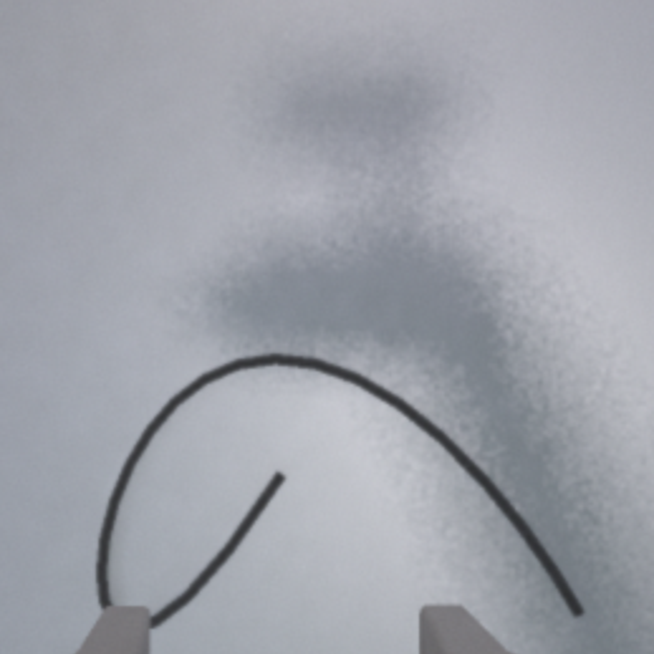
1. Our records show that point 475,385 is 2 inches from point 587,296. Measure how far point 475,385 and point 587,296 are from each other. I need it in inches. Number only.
2
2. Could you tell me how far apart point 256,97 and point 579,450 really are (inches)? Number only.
7
